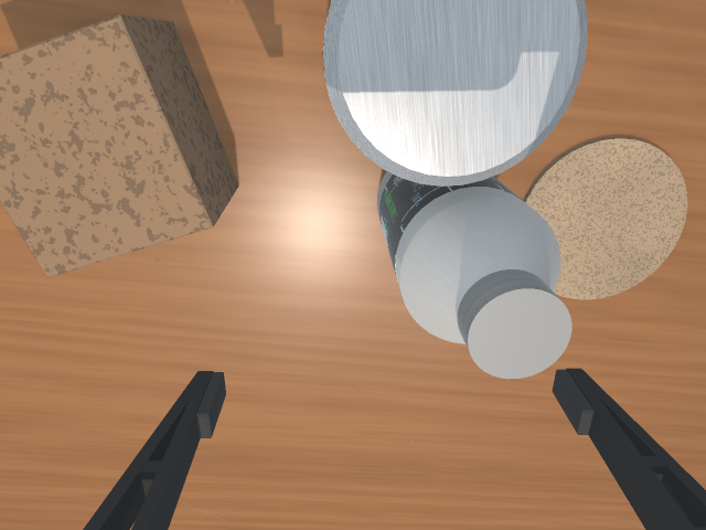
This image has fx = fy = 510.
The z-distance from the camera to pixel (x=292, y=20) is 9.1 in.
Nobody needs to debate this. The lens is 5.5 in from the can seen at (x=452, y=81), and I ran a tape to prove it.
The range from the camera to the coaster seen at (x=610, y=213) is 10.6 in.
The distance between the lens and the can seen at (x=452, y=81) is 5.5 in.
